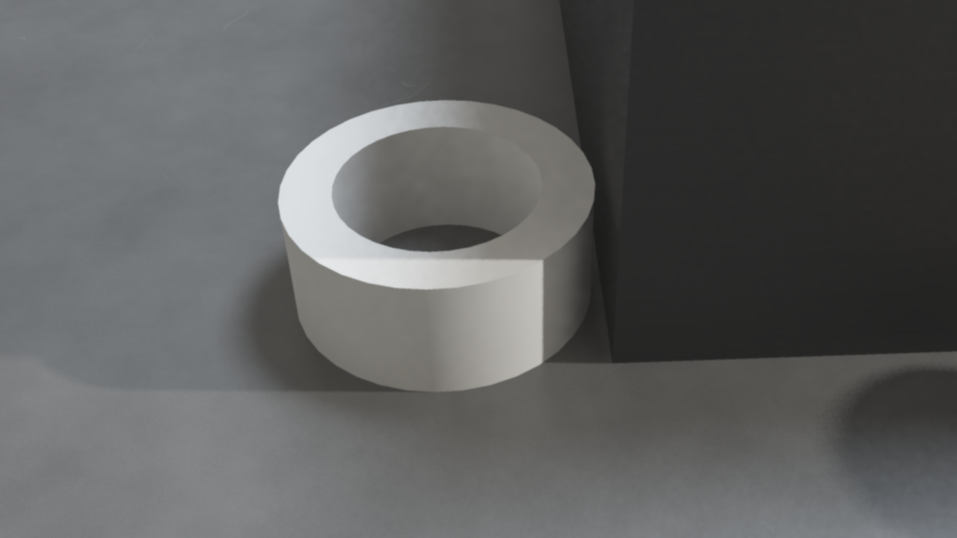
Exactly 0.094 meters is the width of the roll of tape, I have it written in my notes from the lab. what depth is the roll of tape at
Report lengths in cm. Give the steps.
Actual span = 9.4 cm, as given
Opposite edges: (291, 271), (593, 219)
Span in the image = √((593 - 291)² + (271 - 219)²) = 306 px
Focal length ≈ 1170 px
Depth = focal length × actual span / span in the image = 1170 × 9.4 / 306 = 35.9 cm
